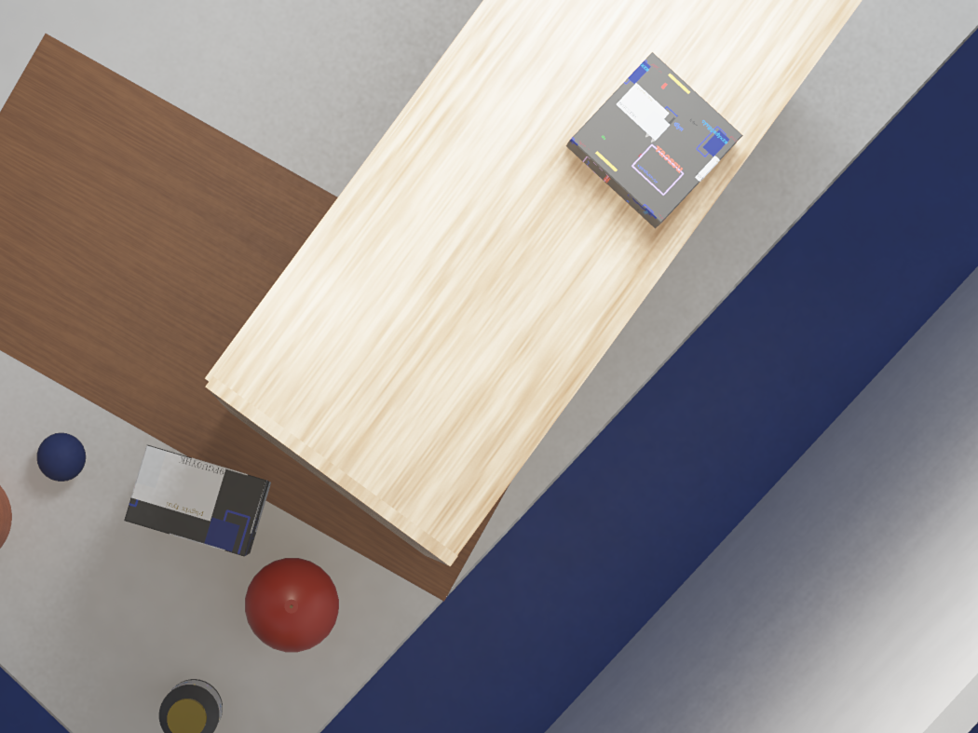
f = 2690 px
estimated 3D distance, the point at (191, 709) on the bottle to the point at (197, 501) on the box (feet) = 0.5
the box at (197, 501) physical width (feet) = 0.2
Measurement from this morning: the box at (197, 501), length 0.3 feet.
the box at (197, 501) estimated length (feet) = 0.3
